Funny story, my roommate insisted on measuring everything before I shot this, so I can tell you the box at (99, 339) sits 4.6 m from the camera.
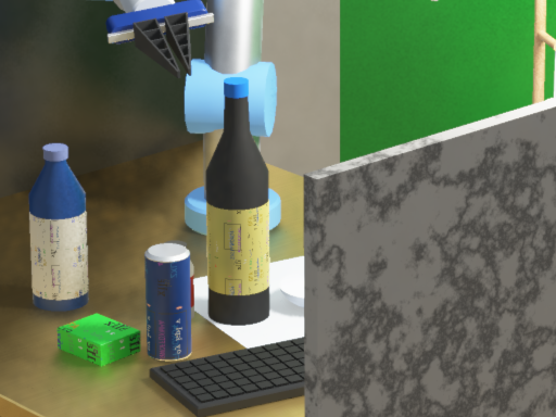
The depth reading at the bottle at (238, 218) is 4.68 m.
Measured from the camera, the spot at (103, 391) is 4.5 m away.
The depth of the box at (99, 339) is 4.6 m.
